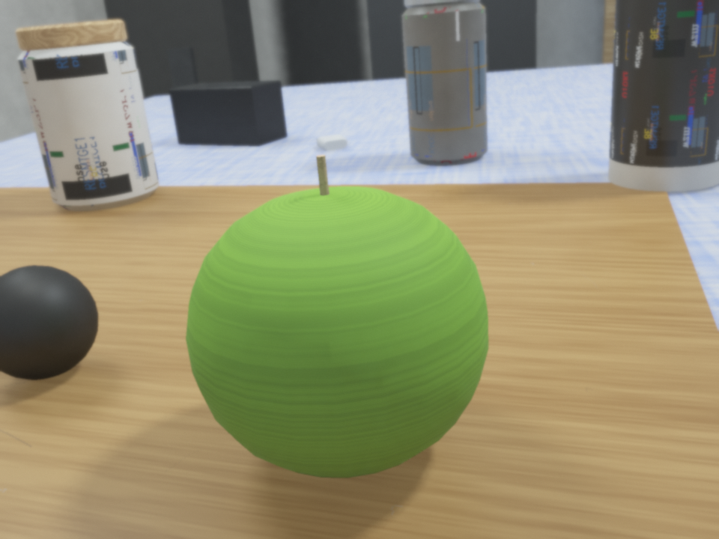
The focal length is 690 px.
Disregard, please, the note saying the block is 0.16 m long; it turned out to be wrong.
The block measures 0.064 m across.
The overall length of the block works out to 0.123 m.
